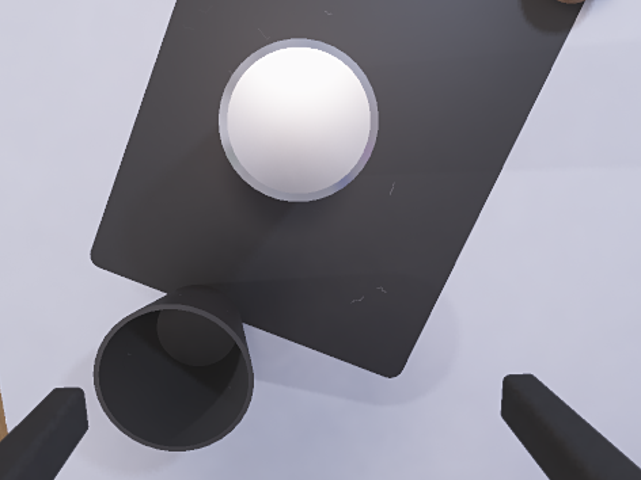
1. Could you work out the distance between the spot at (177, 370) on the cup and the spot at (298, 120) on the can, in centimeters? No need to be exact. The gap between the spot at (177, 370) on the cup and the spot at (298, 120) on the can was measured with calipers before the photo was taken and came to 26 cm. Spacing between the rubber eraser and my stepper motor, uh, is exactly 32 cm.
26
